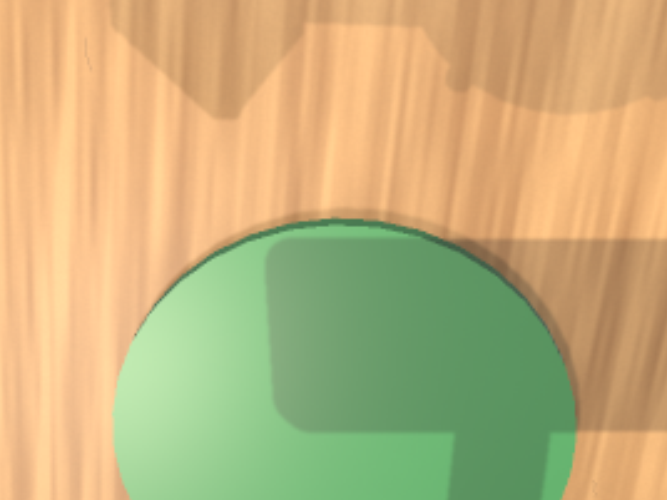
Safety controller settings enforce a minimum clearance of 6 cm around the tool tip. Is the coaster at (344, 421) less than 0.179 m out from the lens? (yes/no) no
